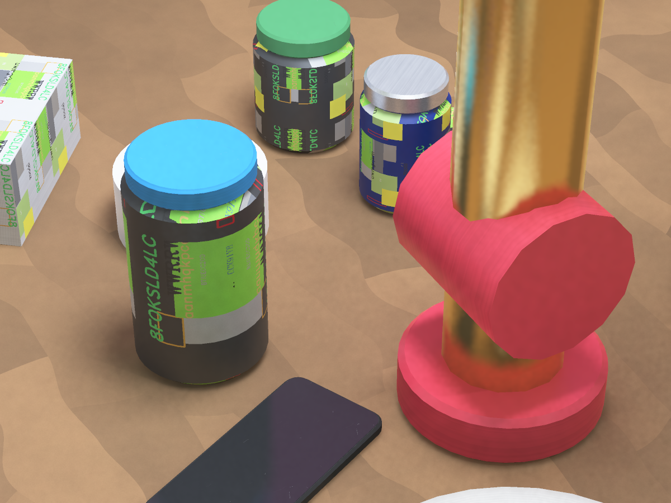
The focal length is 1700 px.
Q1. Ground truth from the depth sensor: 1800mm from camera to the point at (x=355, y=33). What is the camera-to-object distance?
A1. 1800mm

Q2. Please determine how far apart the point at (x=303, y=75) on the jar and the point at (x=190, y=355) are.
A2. 345mm

